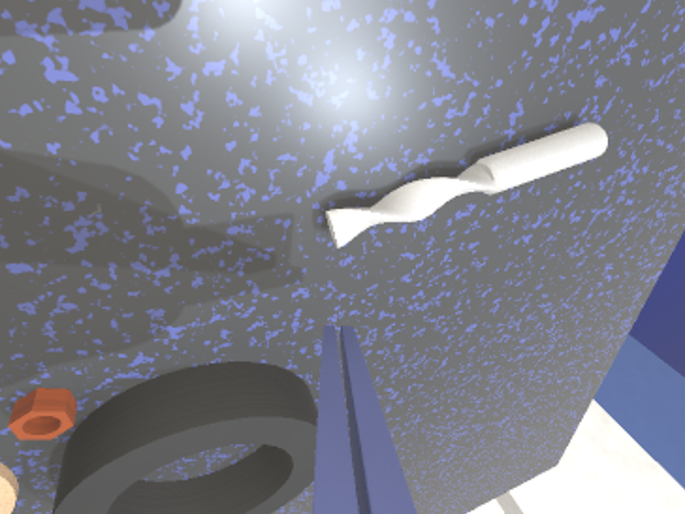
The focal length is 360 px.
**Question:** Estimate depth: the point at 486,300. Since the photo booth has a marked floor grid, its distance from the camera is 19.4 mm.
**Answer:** I think there's been a mix-up: it looks like 19.4 centimetres, not 19.4 mm.

